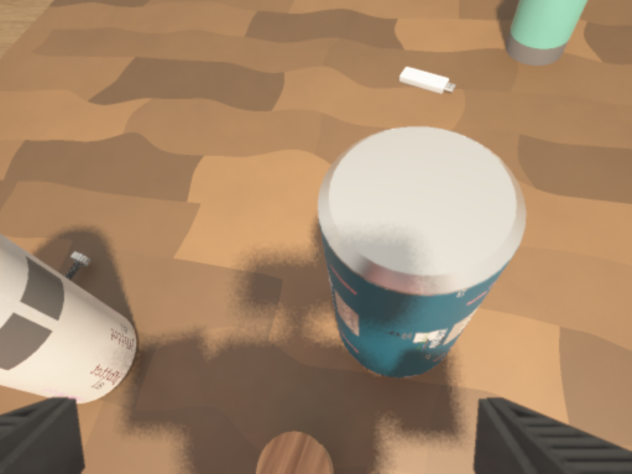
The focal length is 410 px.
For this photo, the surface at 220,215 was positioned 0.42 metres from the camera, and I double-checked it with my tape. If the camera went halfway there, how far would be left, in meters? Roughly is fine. 0.21 metres.
